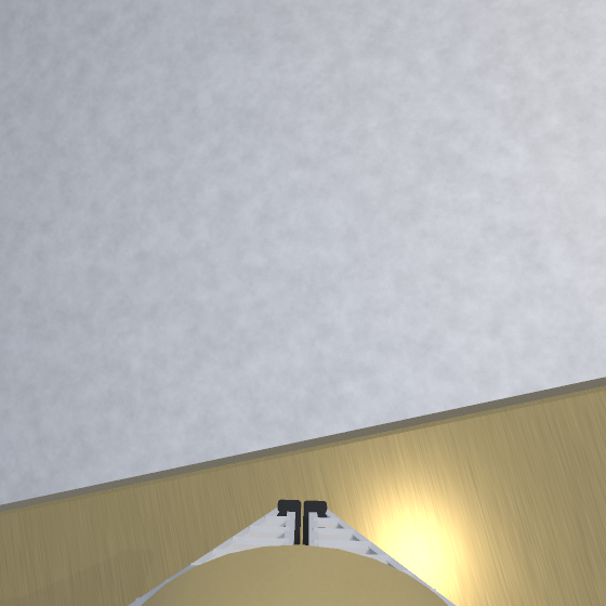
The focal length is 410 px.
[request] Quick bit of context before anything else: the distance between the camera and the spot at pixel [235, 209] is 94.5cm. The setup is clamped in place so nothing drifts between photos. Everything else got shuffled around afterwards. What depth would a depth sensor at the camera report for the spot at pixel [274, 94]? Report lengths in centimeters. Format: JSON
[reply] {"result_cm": 95.8}
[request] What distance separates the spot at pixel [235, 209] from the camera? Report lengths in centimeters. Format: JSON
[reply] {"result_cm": 94.5}
